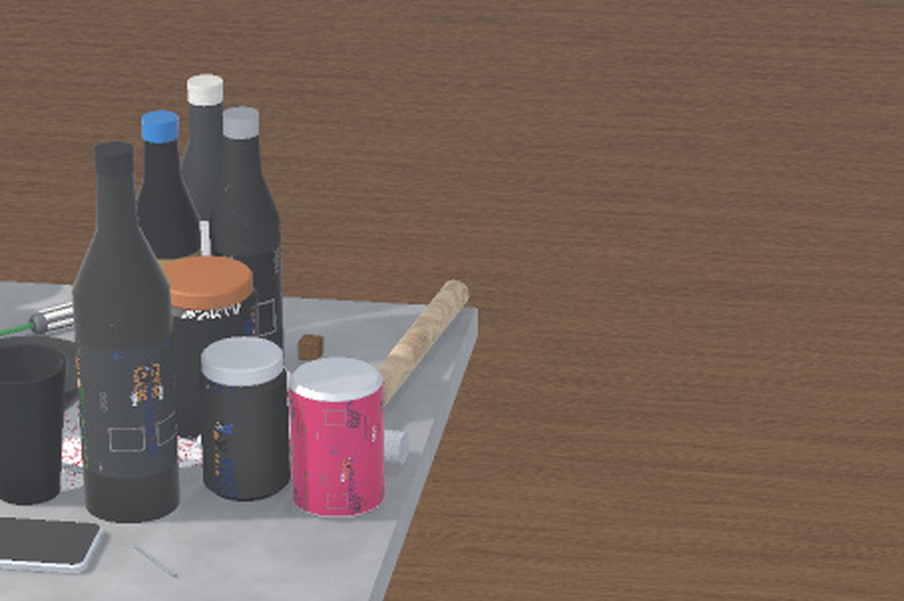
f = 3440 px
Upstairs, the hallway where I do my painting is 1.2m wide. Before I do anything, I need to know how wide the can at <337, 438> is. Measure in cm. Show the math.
Depth ≈ 268.2 cm
Endpoints: (291, 438), (383, 438)
Size in the image = 383 − 291 = 92 px
True size = depth × size in the image / focal length = 268.2 × 92 / 3440 = 7.2 cm
